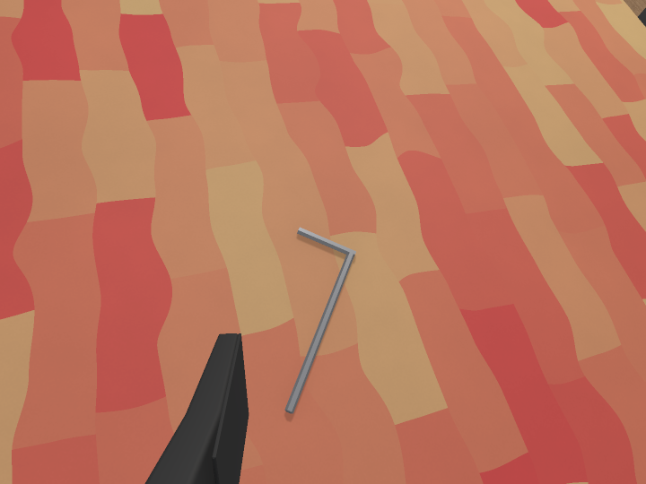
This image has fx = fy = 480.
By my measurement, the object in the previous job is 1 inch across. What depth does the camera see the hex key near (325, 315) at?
7.6 inches.

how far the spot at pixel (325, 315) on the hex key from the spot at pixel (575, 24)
11.8 inches.

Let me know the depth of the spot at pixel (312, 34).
11.1 inches.

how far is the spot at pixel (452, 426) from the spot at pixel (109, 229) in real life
6.2 inches.

